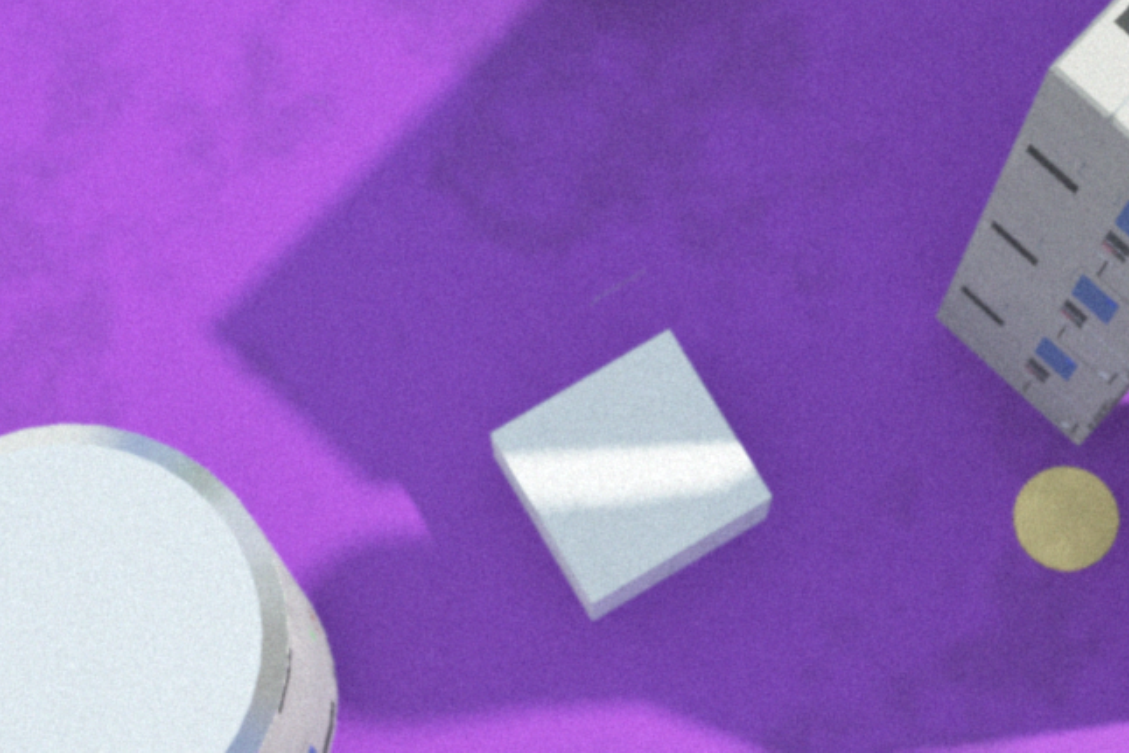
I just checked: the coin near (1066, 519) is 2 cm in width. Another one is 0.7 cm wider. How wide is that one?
2.7 cm.
